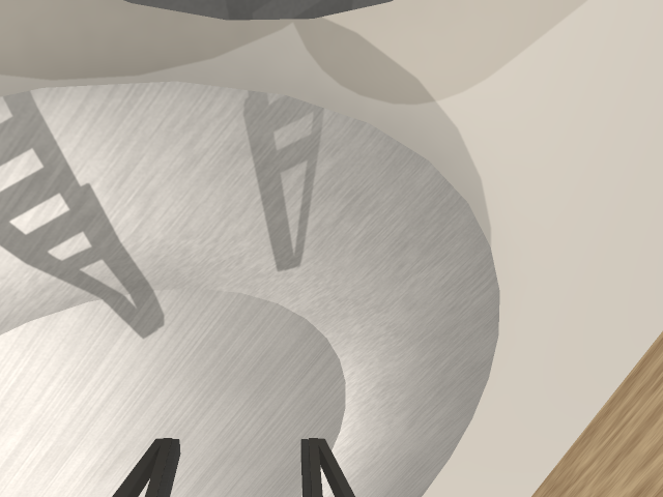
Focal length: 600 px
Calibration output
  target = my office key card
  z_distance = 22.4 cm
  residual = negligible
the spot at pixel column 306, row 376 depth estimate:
18.8 cm.
